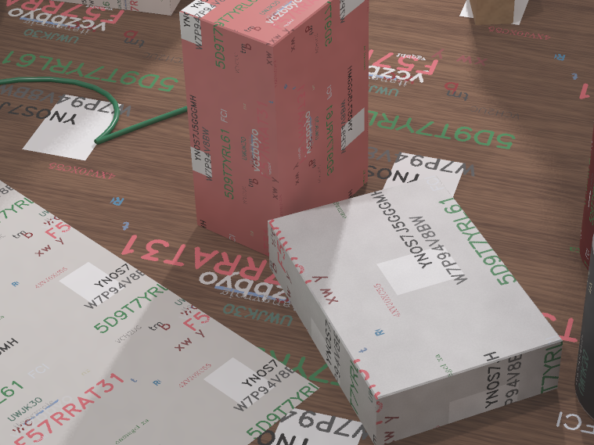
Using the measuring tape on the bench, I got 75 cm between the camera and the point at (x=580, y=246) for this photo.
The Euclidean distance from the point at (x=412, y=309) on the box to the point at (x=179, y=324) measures 11.2 cm.
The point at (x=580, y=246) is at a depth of 75 cm.
